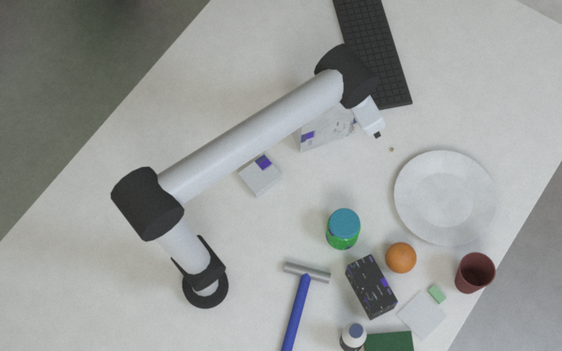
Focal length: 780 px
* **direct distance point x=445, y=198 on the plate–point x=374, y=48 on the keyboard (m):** 0.45
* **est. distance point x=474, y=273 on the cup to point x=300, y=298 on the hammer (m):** 0.42
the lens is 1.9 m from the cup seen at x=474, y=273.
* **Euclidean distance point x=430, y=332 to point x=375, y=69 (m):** 0.72
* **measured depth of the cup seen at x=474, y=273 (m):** 1.9
